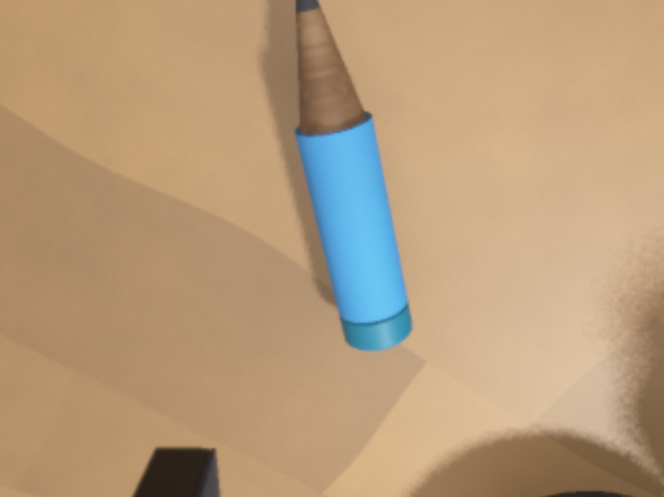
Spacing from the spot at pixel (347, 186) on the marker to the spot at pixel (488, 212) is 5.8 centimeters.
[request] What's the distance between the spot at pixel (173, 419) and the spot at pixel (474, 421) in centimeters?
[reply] 12.1 centimeters
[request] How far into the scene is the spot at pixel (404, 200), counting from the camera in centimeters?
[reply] 28.2 centimeters
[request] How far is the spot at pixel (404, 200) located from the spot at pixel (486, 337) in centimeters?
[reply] 6.4 centimeters
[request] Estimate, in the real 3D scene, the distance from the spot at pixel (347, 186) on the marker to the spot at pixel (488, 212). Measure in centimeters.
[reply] 5.8 centimeters
